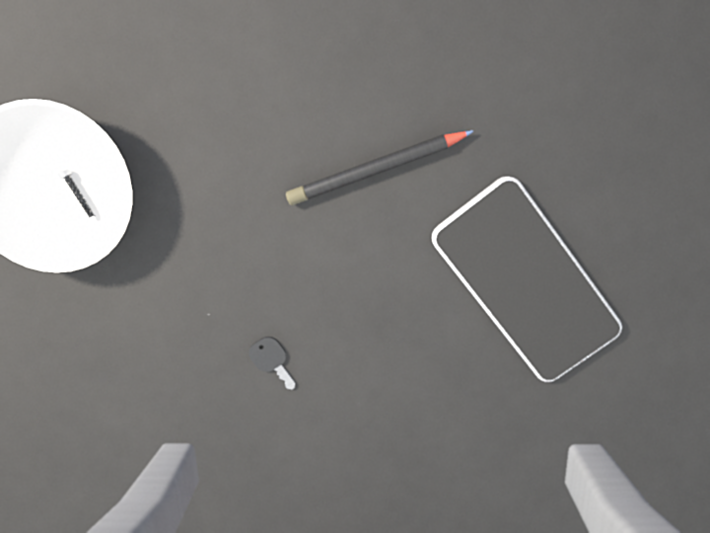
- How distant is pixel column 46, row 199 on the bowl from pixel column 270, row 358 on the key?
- 0.206 metres
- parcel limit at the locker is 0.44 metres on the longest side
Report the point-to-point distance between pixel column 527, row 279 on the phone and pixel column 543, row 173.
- 0.081 metres
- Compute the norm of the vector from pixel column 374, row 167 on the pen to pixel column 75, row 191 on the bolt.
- 0.218 metres
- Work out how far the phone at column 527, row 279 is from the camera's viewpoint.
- 0.424 metres
